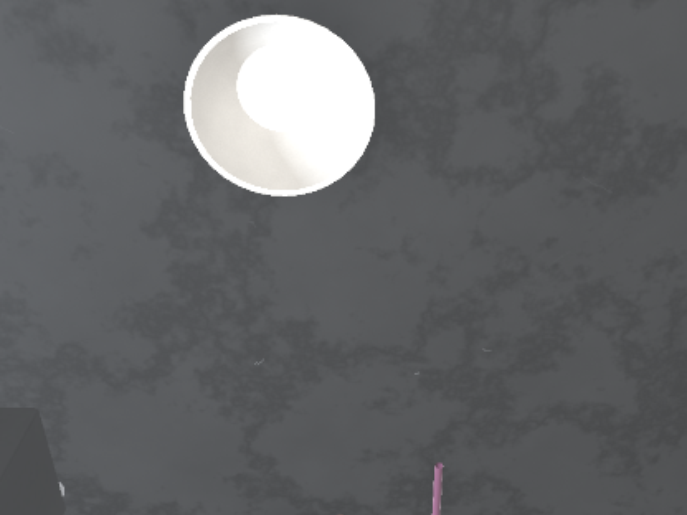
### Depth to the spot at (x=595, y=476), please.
approximately 567 millimetres

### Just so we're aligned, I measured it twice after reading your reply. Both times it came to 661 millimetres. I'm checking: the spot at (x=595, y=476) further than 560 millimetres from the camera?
yes

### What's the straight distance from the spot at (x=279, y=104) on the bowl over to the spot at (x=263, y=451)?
approximately 292 millimetres

